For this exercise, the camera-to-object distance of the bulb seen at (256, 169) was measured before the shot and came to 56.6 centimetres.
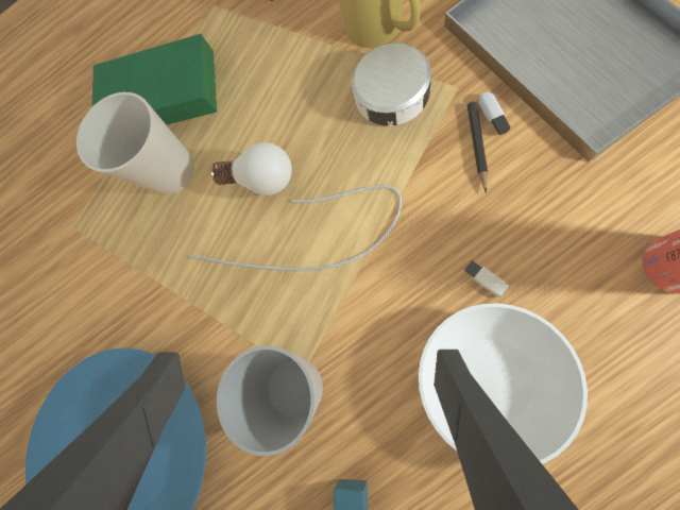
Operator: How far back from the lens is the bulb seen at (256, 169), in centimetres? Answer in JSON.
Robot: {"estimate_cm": 56.6}
